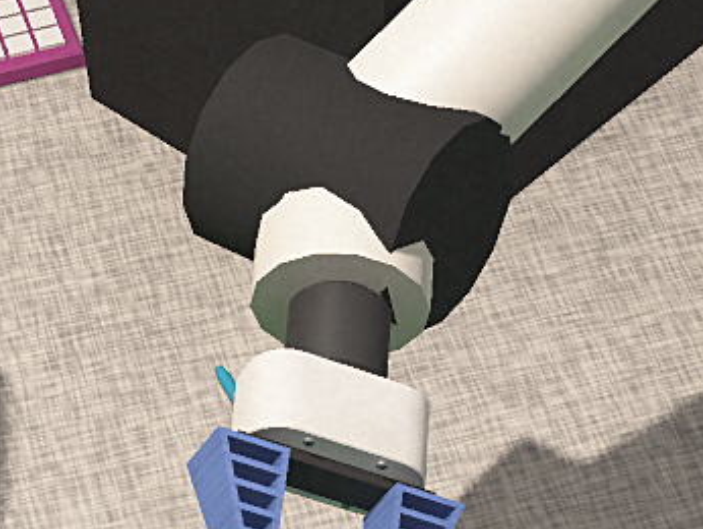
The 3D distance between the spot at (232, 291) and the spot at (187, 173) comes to 0.44 m.
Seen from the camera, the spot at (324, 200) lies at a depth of 1.41 m.
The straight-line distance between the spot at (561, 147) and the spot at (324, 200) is 0.55 m.
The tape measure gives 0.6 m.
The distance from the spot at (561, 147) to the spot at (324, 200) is 0.6 m.
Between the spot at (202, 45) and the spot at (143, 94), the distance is 0.1 m.
